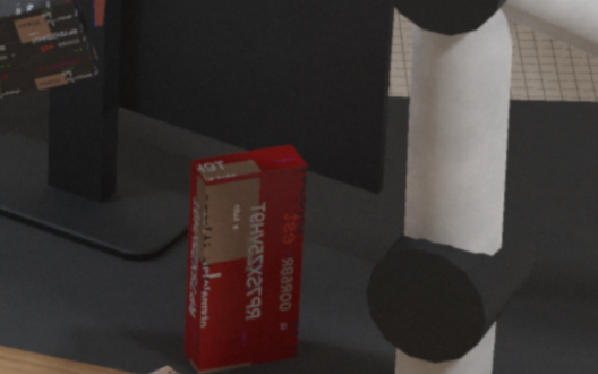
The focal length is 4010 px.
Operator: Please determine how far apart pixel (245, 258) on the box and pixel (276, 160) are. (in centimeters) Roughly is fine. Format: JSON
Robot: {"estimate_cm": 9}
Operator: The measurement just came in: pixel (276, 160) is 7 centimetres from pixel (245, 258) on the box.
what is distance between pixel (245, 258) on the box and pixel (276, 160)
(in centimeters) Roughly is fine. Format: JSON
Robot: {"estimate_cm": 7}
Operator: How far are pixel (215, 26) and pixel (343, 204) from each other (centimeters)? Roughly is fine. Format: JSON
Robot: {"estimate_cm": 20}
